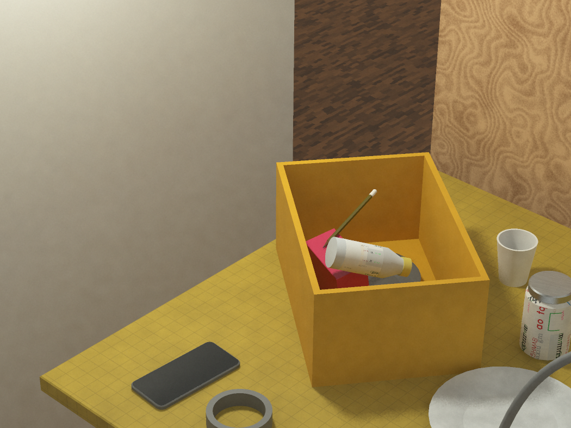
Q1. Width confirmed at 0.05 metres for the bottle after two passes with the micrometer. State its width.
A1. 0.05 metres

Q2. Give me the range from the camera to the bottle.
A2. 2.19 metres

